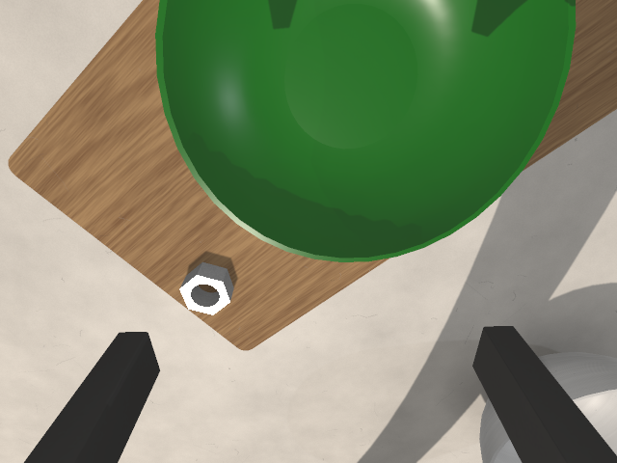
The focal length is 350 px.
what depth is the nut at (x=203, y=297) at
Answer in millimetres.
Approximately 265 millimeters
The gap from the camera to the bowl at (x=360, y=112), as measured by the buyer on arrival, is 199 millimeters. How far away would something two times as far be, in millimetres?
398 millimeters
